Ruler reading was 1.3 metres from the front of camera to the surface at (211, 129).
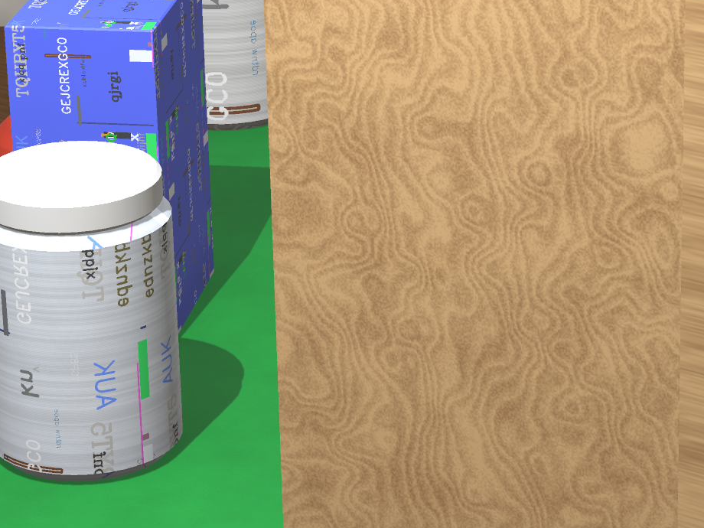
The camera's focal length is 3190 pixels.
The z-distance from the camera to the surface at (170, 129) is 1.081 metres.
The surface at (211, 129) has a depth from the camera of 1.3 metres.
